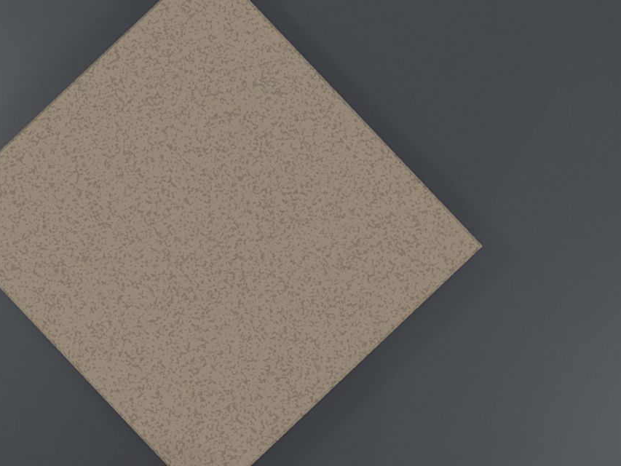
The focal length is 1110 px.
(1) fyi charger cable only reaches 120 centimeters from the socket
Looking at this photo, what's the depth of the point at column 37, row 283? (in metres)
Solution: The point at column 37, row 283 is at a depth of 0.316 m.
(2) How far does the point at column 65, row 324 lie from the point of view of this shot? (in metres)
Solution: The distance between the lens and the point at column 65, row 324 is 0.316 m.
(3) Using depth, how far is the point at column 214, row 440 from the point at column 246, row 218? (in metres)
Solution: A string stretched from the point at column 214, row 440 to the point at column 246, row 218 would measure 0.064 m.
